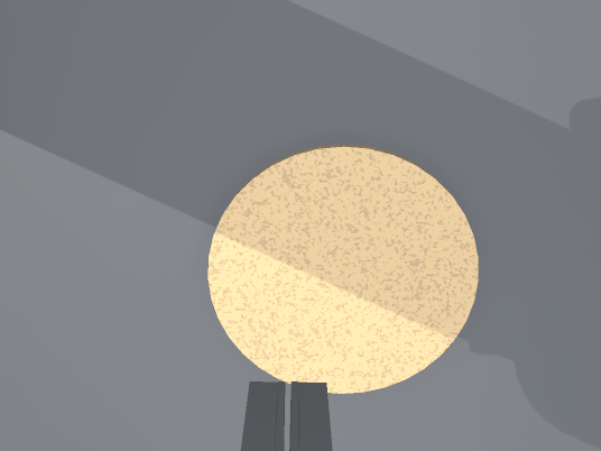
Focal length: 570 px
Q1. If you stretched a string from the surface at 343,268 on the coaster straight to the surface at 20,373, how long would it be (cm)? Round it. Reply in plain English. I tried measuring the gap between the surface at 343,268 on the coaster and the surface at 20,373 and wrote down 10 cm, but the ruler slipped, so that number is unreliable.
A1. They're about 13 cm apart.

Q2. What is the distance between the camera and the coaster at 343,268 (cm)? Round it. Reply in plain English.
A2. Maybe 20 cm.

